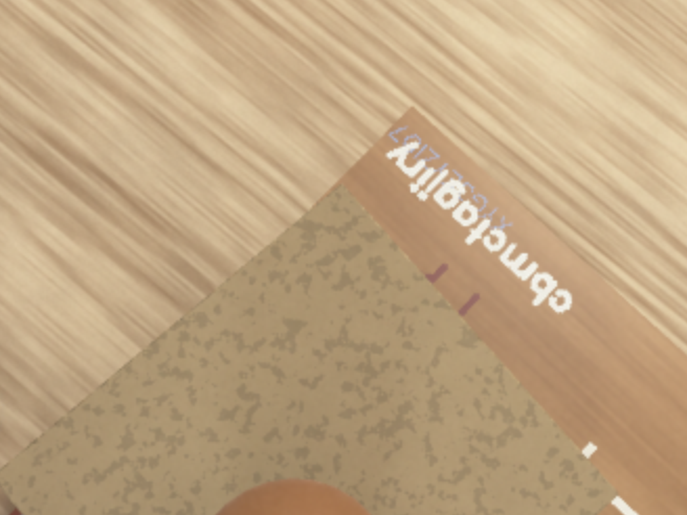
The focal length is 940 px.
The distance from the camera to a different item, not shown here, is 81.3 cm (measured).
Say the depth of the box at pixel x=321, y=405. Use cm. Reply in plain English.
27.4 cm from the camera.
